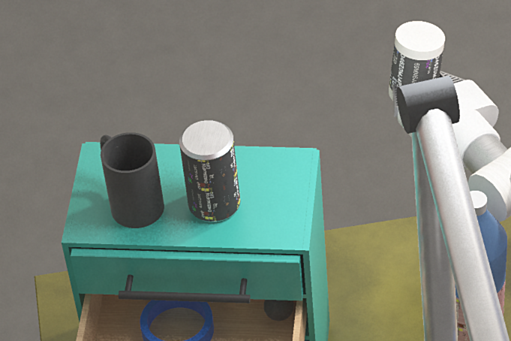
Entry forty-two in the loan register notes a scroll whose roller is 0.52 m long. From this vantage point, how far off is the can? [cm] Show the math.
True size ≈ 13.1 cm
Endpoints: (203, 121), (217, 221)
Size in pixels = √((217 - 203)² + (221 - 121)²) = 101 px
Focal length ≈ 1890 px
Depth = focal length × true size / size in pixels = 1890 × 13.1 / 101 = 245.1 cm
